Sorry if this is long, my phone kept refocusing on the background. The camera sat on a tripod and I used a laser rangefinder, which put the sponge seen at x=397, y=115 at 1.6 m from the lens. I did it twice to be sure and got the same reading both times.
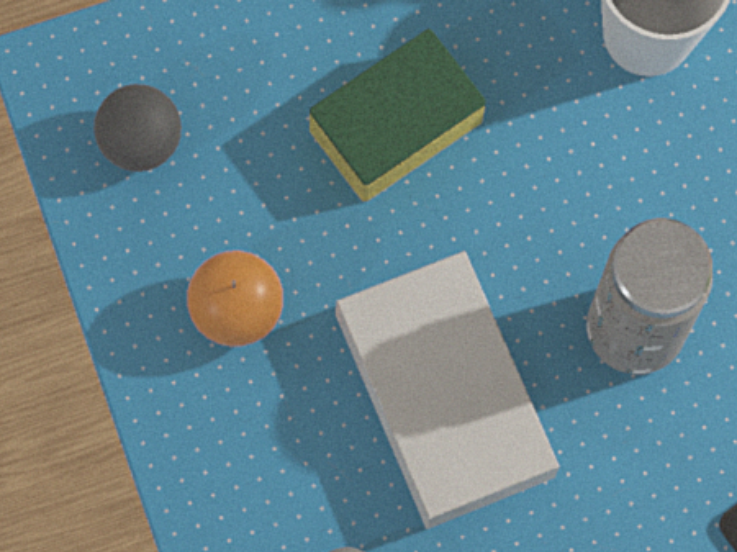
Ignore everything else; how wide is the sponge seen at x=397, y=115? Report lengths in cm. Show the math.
Depth ≈ 160.0 cm (your figure)
Edges: (367, 70), (428, 160)
Size in pixels = √((428 − 367)² + (160 − 70)²) = 109 px
Focal length ≈ 2850 px
Real size = depth × size in pixels / focal length = 160.0 × 109 / 2850 = 6.1 cm
